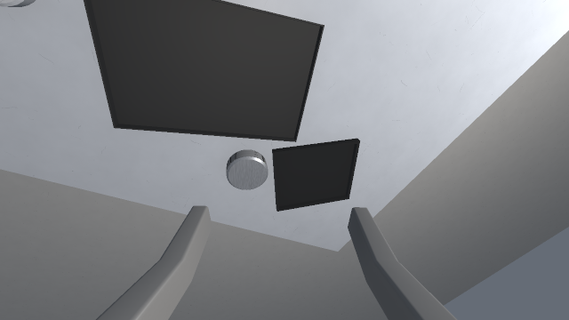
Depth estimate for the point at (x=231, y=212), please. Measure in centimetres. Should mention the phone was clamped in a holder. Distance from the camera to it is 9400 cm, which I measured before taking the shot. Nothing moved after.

That 9400 cm doesn't fit this picture. I'd estimate 53.2 cm.

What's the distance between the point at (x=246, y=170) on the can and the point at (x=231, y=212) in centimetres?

16.1 cm

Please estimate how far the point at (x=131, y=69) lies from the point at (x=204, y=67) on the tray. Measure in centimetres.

10.6 cm

